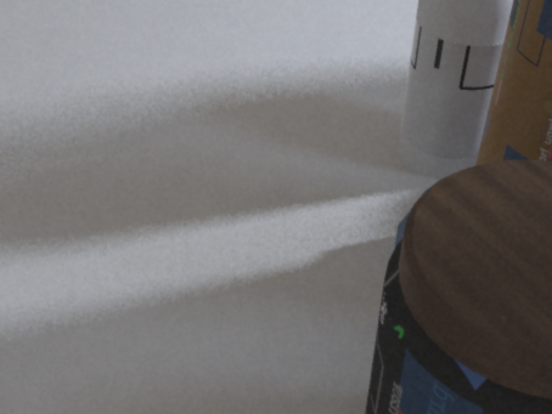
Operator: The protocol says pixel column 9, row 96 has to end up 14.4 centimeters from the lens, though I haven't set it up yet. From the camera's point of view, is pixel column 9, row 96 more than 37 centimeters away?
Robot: yep
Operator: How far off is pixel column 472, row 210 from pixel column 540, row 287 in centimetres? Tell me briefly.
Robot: A string stretched from pixel column 540, row 287 to pixel column 472, row 210 would measure 3 centimeters.
